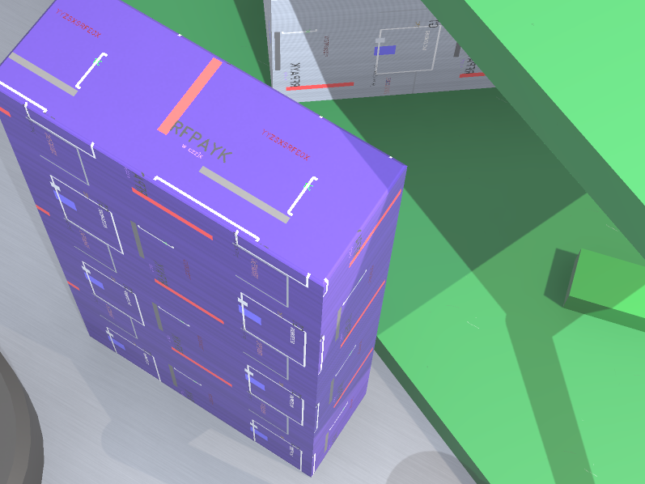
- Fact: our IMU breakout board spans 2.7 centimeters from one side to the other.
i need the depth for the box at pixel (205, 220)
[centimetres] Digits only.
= 31.9
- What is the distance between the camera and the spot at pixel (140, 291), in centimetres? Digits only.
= 40.7
